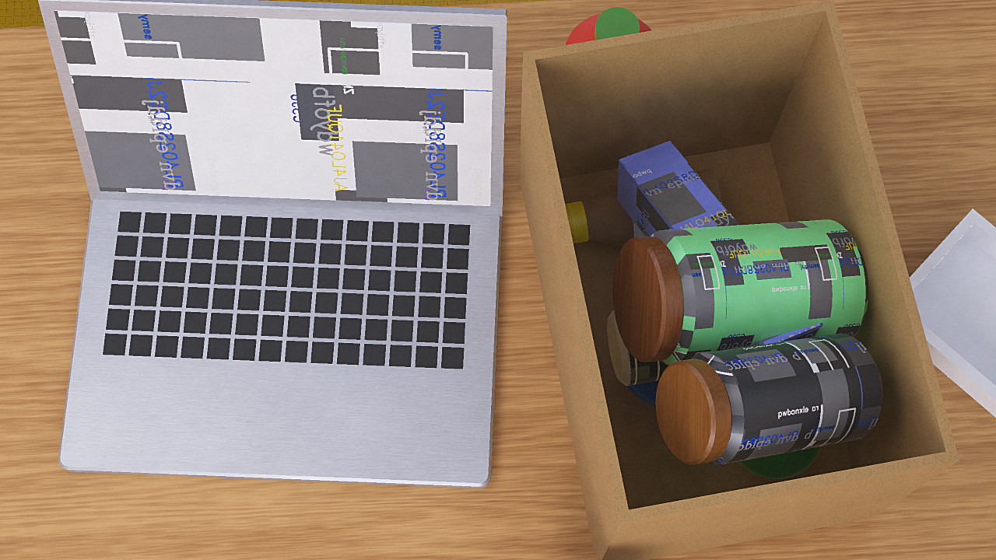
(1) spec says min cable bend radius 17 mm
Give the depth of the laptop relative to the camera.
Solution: 1153 mm.
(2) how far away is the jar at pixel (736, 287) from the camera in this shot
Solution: 946 mm.
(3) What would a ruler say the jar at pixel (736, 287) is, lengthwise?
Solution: 160 mm.
